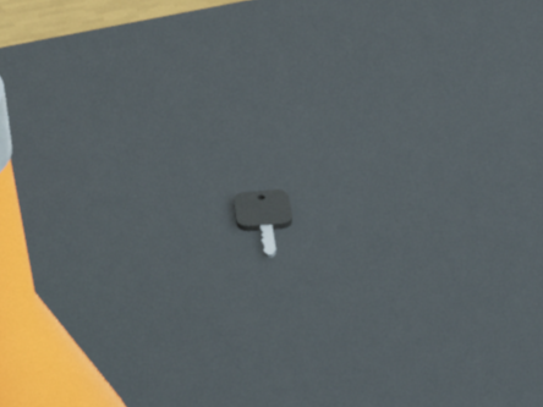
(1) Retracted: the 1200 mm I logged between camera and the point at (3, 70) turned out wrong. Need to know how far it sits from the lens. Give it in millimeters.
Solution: about 931 mm
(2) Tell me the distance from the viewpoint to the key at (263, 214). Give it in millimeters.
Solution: about 820 mm
